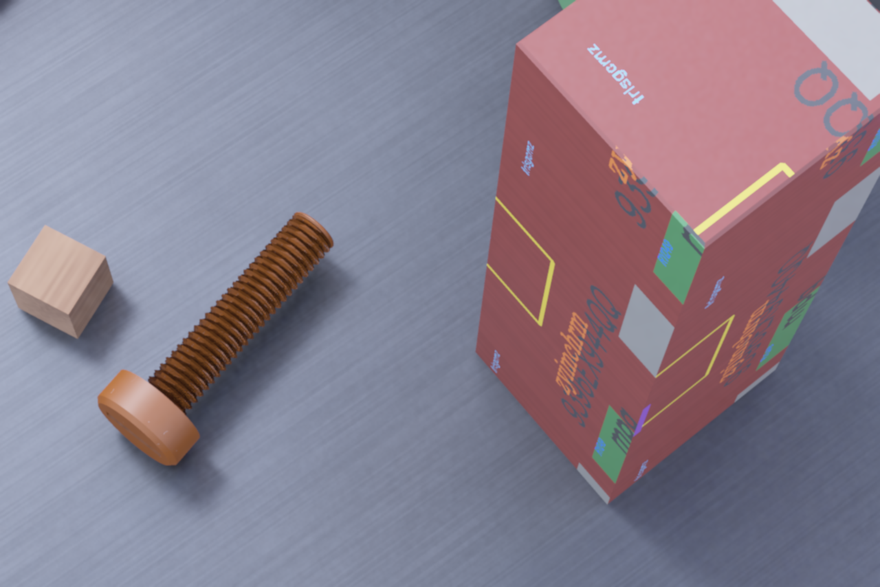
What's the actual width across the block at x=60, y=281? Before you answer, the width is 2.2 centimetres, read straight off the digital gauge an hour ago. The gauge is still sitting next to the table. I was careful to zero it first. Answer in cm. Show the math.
Actual span = 2.2 cm, as given
There's nothing to calculate: the width is 2.2 cm.
